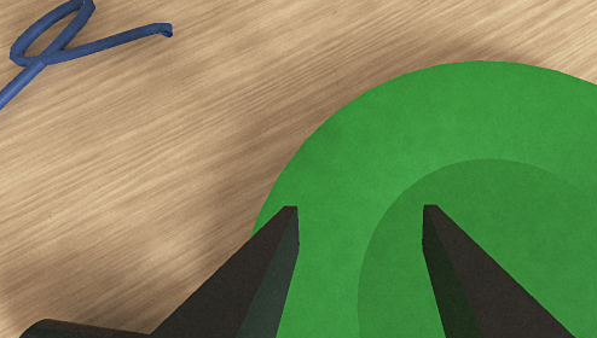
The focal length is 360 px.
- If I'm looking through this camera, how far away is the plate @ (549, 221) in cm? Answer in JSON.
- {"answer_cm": 14.6}
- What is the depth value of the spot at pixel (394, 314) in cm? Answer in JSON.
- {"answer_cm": 15}
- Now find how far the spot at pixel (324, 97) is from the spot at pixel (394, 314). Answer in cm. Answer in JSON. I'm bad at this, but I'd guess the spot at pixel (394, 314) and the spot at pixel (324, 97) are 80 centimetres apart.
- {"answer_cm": 10.6}
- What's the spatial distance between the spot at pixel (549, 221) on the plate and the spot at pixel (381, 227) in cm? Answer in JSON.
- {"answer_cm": 7.5}
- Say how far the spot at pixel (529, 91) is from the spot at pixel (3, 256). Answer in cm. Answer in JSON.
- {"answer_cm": 24.9}
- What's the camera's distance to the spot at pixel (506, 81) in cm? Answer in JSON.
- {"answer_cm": 15.5}
